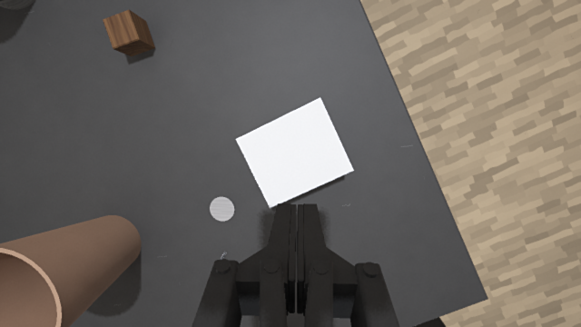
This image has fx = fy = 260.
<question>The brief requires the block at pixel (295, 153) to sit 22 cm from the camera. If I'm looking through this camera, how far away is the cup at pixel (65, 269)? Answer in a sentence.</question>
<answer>Relative to the camera, the cup at pixel (65, 269) sits at a depth of 17.3 cm.</answer>
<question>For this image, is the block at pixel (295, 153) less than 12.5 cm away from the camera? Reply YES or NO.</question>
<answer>NO.</answer>
